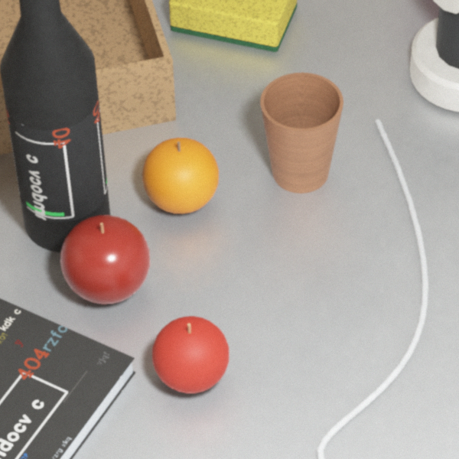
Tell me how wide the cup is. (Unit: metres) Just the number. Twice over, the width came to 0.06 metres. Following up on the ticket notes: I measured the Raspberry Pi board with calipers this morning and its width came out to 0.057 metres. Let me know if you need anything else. 0.06
